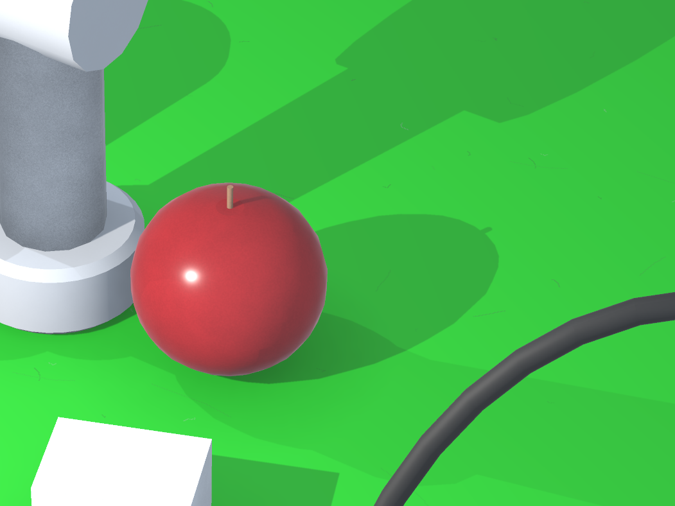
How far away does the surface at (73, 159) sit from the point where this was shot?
117cm
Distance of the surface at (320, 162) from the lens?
131cm
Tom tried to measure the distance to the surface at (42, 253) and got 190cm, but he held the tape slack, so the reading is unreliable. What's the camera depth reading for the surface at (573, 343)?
78cm
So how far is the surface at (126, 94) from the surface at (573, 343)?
61cm
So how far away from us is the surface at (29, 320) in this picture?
120cm
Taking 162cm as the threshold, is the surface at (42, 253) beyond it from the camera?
no
